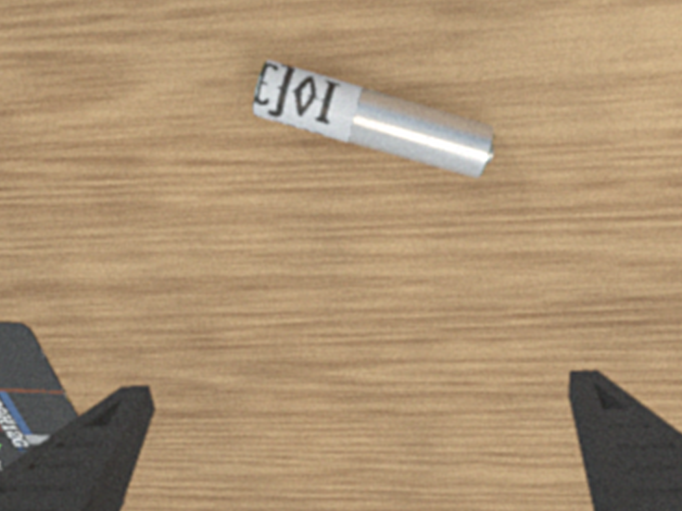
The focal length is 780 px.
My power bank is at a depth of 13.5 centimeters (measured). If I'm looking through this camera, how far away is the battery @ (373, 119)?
The depth is 14.3 centimeters.
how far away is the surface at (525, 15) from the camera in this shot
Maybe 13.4 centimeters.
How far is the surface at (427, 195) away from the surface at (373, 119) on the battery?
I get 2.7 centimeters.
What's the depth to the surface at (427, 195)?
16.3 centimeters, roughly.
